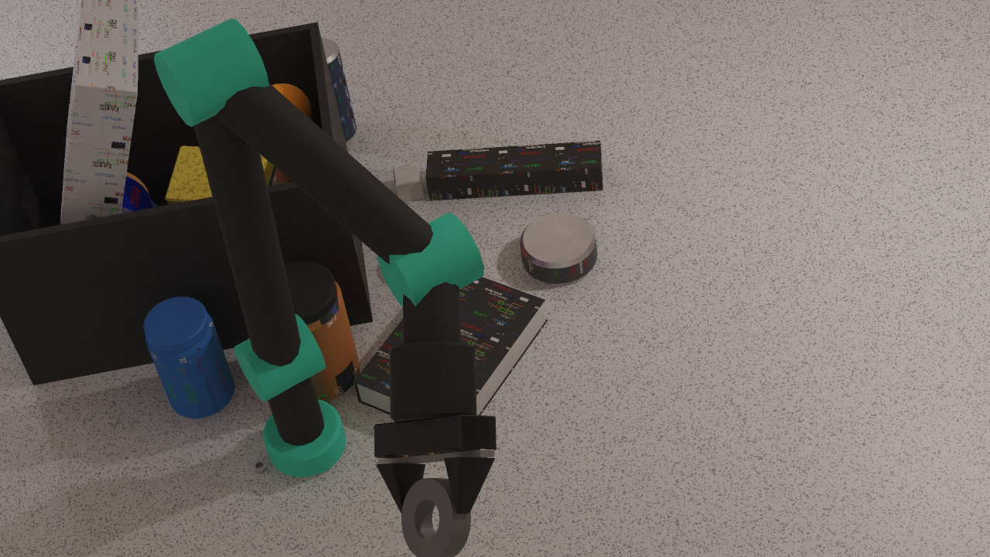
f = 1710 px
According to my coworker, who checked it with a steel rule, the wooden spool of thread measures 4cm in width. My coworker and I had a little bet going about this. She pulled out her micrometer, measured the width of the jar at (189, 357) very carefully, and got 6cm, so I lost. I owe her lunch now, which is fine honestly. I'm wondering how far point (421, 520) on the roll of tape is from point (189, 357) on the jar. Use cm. 38cm
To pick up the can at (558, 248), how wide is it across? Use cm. 7cm wide.
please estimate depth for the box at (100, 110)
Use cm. Depth: 146cm.
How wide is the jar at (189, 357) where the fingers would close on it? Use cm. It's 6cm, as stated.
